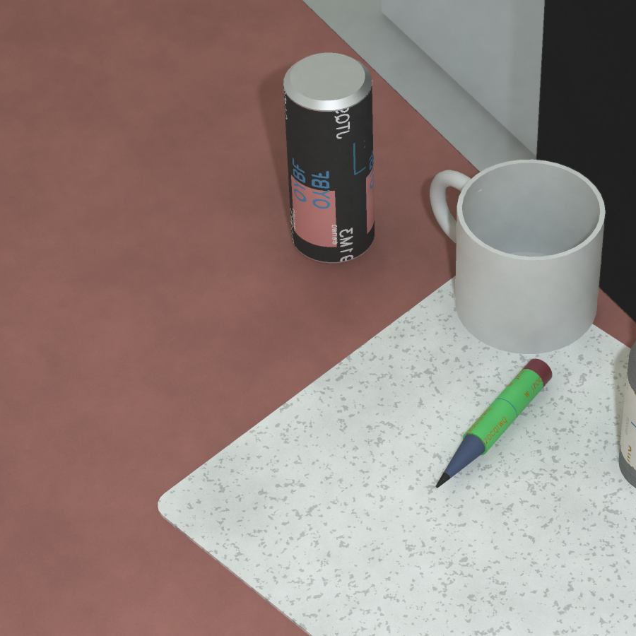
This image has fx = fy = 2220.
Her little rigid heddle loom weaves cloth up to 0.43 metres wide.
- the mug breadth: 0.09 metres
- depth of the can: 1.33 metres
